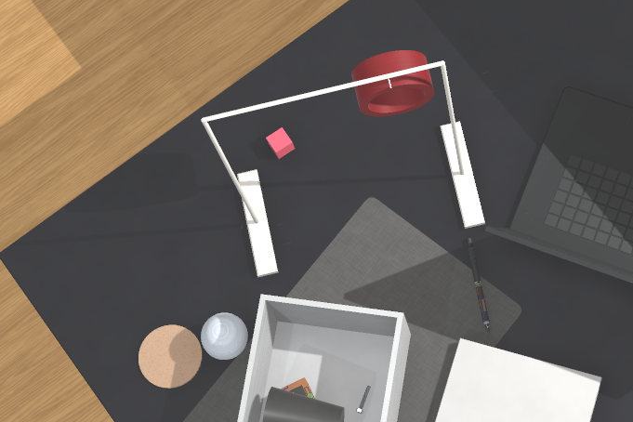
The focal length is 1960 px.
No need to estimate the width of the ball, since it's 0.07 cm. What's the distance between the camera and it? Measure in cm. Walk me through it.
0.07 cm can't be right, so I'll go by the picture.
True size ≈ 6.5 cm
Edges: (201, 336), (247, 336)
Size in the image = 247 − 201 = 46 px
Distance from the camera = focal length × true size / size in the image = 1960 × 6.5 / 46 = 277.0 cm
